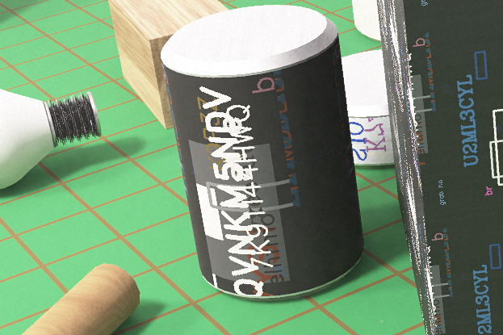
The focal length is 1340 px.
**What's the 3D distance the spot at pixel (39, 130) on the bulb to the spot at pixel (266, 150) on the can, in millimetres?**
200 millimeters

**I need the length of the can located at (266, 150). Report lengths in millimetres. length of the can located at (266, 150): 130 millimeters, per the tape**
130 millimeters

